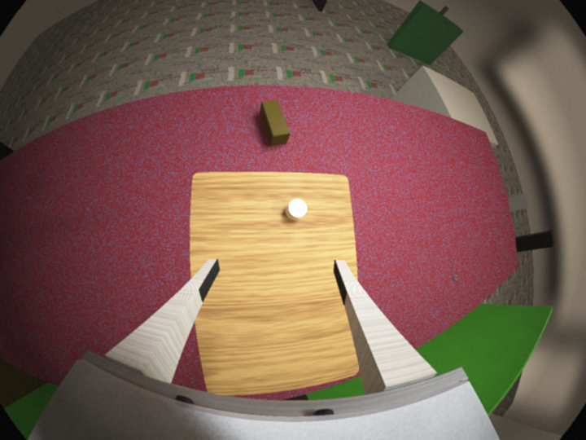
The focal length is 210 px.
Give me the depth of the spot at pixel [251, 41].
1.394 m
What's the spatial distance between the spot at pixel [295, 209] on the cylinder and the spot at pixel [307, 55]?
1.832 m
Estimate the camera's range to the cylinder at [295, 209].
0.33 m
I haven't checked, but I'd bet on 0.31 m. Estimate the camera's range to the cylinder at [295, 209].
0.33 m
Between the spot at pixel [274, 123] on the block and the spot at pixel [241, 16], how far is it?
2.274 m
